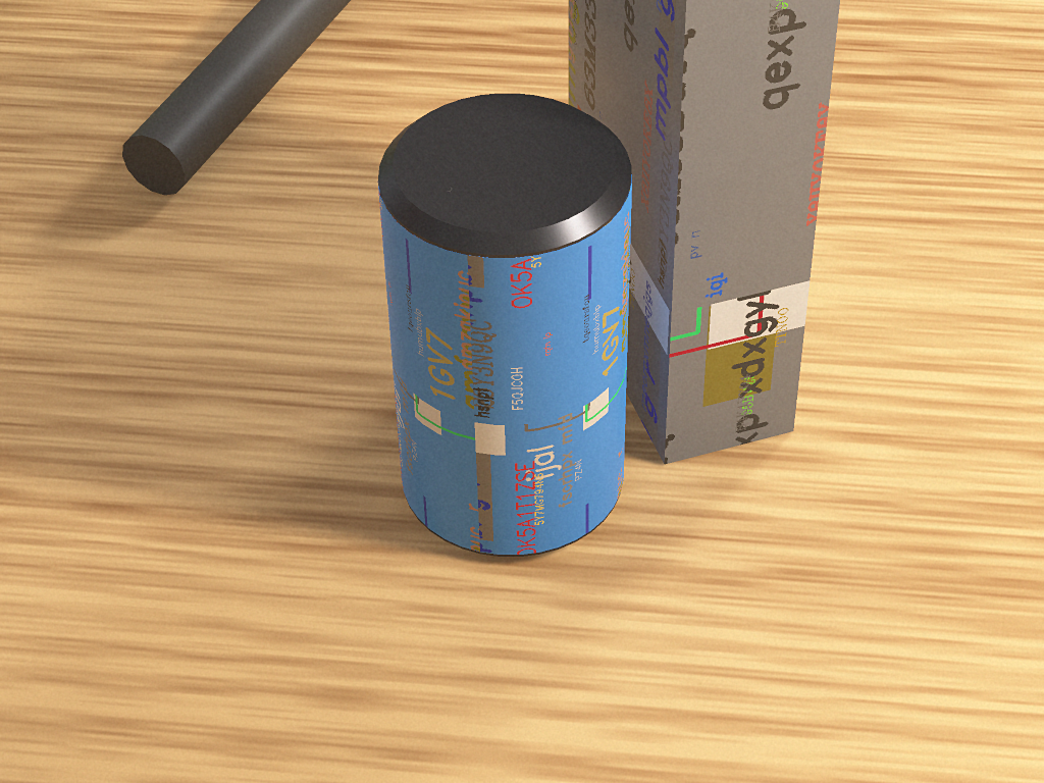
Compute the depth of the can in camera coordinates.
0.539 m
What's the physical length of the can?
0.132 m
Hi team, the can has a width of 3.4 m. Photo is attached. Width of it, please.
That 3.4 m doesn't fit this picture. I'd estimate 0.064 m.
